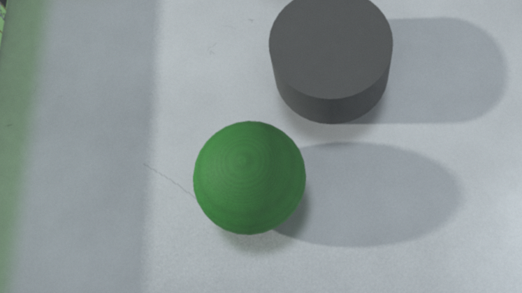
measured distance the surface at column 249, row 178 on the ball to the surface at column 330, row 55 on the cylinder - 5.8 cm
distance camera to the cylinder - 25.5 cm
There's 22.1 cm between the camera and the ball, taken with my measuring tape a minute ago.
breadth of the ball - 3.8 cm
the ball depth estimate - 22.1 cm
